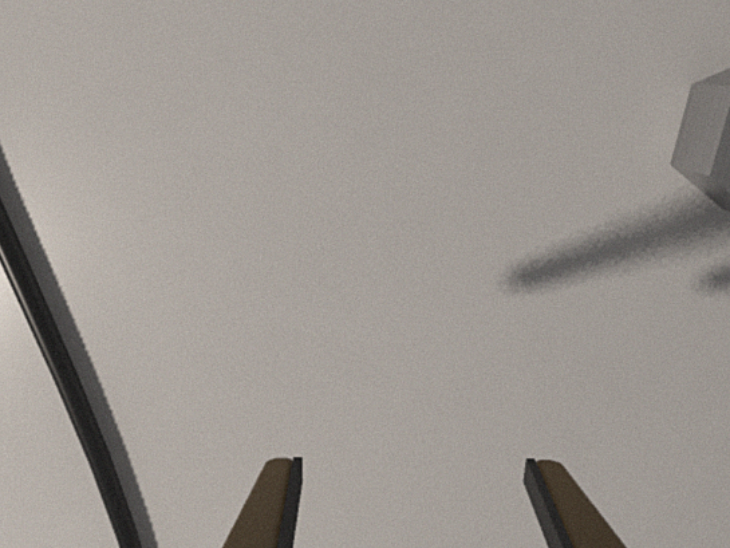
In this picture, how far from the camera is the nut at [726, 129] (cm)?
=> It's about 12 centimetres away.
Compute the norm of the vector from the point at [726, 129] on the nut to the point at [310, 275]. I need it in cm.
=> Estimated: 9.8 centimetres.
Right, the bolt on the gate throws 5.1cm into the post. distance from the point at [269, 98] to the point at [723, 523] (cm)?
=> It's about 17.7 centimetres.
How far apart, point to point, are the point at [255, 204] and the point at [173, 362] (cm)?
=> Approximately 4.9 centimetres.
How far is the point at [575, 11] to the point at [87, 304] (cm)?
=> Roughly 13.6 centimetres.
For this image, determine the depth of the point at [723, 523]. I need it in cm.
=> Depth: 17.4 centimetres.
